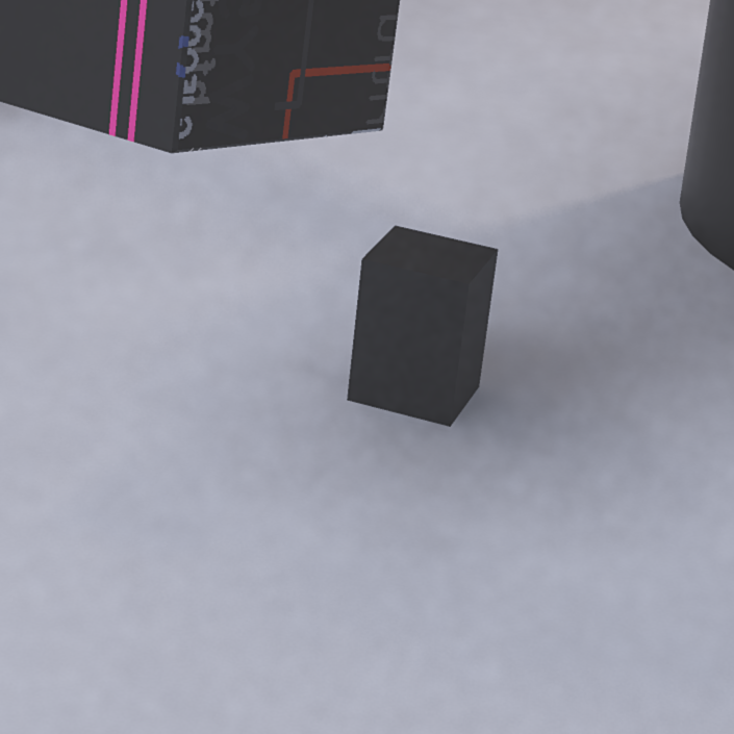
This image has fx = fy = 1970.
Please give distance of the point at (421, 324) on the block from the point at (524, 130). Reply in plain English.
I'd say 0.271 m.

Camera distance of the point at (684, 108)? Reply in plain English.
Maybe 0.873 m.

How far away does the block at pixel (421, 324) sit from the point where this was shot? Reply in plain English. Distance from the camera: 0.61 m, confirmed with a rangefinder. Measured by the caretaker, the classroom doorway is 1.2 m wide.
It's 0.61 m away.

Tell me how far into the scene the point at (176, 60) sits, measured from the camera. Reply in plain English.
The camera is 0.398 m from the point at (176, 60).

